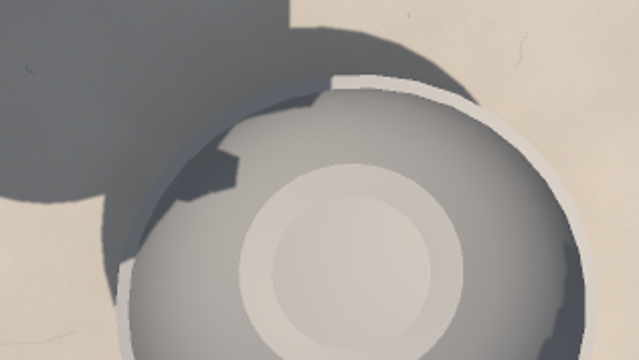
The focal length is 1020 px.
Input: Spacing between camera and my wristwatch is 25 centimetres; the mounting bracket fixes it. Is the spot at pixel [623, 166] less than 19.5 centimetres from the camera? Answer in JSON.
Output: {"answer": false}
